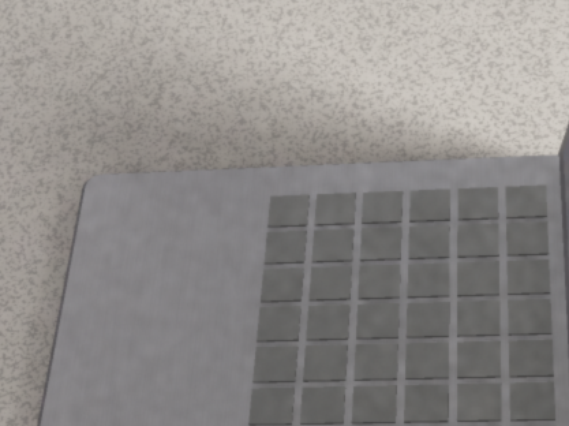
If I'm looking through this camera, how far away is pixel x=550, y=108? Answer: ~715 millimetres
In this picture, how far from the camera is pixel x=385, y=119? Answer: ~724 millimetres
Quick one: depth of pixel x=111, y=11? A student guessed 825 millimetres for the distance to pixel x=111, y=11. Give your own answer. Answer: ~794 millimetres
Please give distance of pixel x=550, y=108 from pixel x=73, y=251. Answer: ~210 millimetres
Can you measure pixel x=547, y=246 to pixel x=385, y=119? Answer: ~108 millimetres
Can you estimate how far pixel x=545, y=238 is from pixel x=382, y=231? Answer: ~64 millimetres
